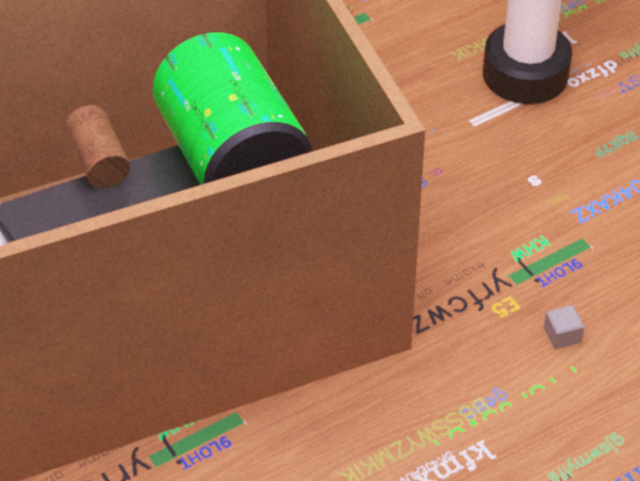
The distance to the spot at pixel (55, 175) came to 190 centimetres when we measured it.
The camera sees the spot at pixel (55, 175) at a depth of 190 centimetres.
